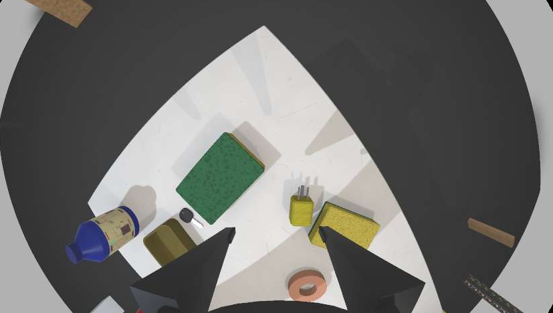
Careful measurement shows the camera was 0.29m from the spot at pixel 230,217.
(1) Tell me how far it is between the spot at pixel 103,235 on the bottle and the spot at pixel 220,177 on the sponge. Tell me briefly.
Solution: I get 0.212m.
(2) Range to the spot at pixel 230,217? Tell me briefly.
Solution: That's given as 0.29m.
